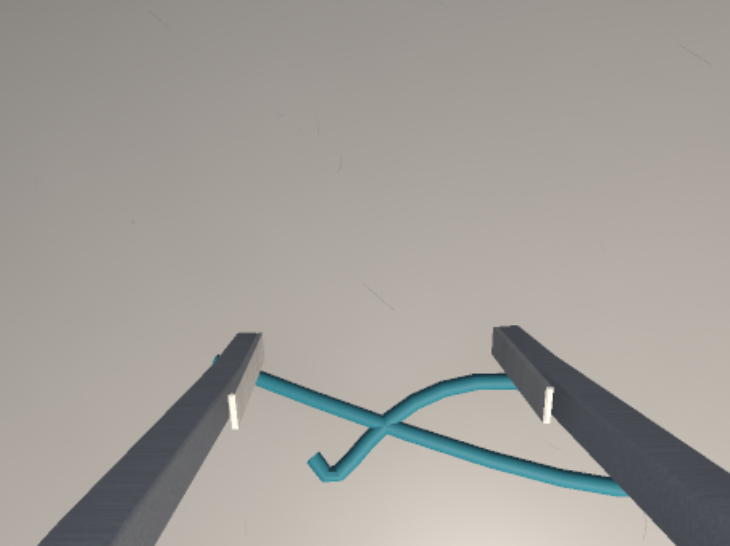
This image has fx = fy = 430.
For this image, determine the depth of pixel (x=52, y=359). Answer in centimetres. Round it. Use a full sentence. The depth of pixel (x=52, y=359) is 16 cm.
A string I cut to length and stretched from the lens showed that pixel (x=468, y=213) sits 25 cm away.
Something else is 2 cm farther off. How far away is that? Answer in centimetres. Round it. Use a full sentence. It works out to 27 cm.
